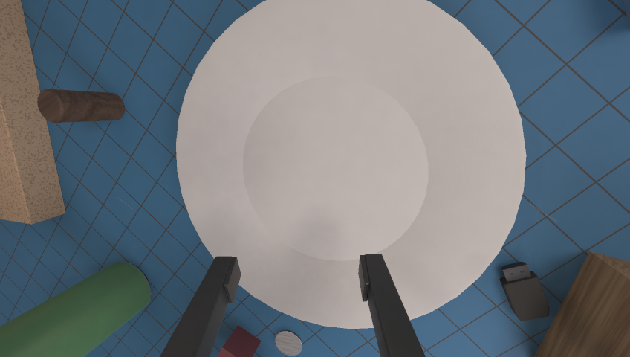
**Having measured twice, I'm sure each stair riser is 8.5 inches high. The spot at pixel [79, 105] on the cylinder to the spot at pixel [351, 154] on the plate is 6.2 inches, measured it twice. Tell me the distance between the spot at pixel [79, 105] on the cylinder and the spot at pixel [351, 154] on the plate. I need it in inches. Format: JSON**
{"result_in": 6.2}

